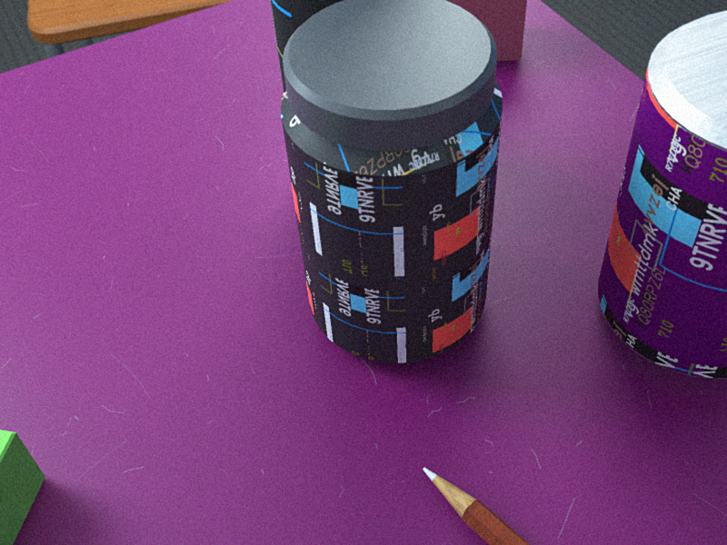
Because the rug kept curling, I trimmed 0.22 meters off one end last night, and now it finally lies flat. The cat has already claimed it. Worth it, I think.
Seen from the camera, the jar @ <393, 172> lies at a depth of 0.25 meters.
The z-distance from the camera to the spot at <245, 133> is 0.42 meters.
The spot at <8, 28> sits 2.24 meters from the camera.
